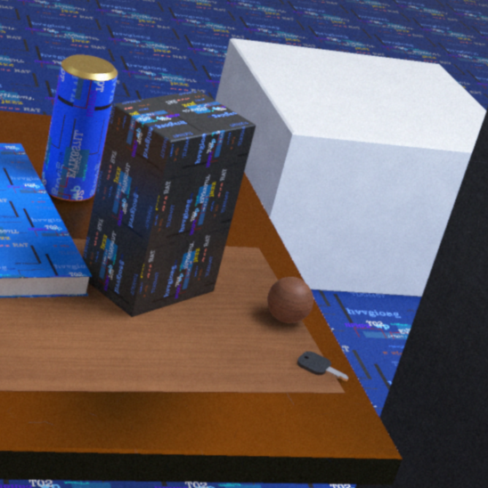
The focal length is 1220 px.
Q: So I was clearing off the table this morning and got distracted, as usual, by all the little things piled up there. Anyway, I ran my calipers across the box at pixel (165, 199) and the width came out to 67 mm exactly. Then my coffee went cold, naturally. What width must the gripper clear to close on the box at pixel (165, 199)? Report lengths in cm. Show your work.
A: Actual size = 6.7 cm, as given
There's nothing to calculate: the width is 6.7 cm.
